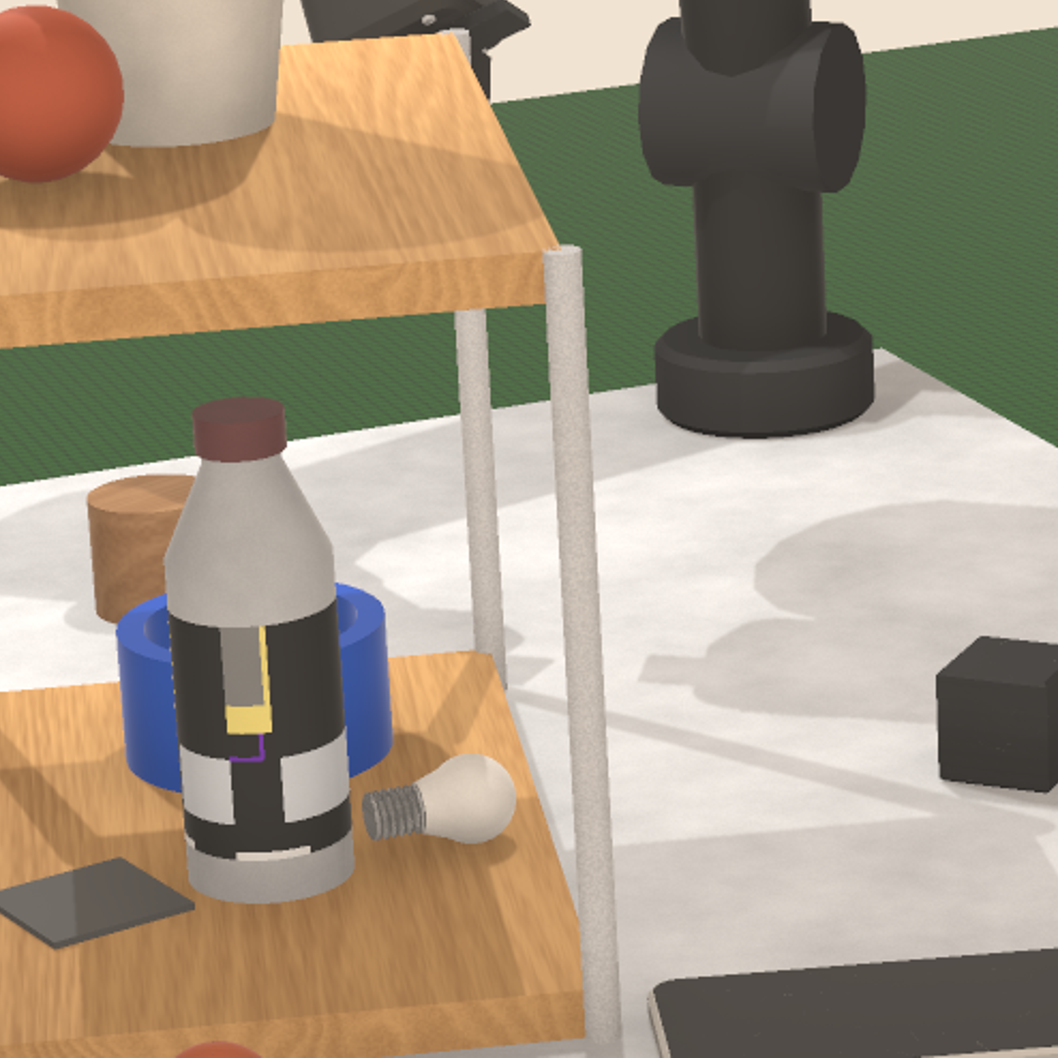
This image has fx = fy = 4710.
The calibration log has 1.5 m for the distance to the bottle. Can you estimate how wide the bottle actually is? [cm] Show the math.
Distance = 150.0 cm, as given
Edge pixels: (173, 656), (339, 643)
Size in pixels = sqrt((339 - 173)**2 + (656 - 643)**2) = 167 px
Actual size = distance * size in pixels / focal length = 150.0 * 167 / 4710 = 5.3 cm
